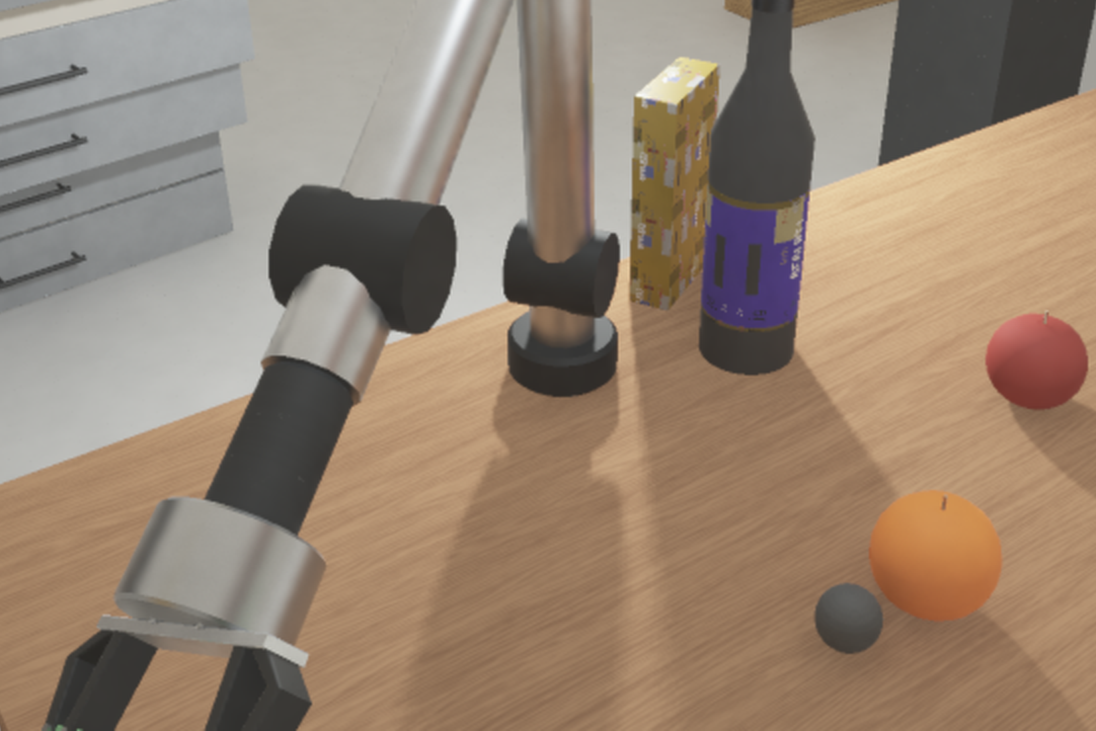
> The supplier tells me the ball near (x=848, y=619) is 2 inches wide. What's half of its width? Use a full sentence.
That would be 1 inch.
